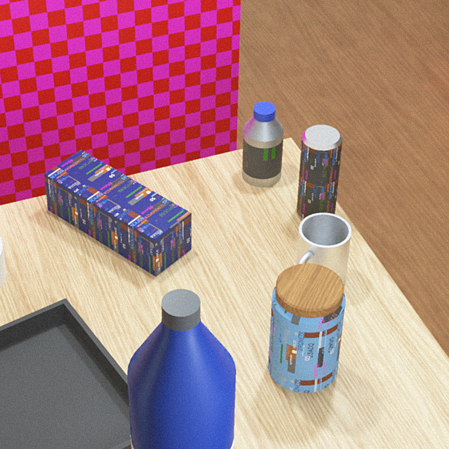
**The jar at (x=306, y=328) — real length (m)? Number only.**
0.155

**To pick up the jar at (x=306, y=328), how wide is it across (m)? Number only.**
0.081

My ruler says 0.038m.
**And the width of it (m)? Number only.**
0.038

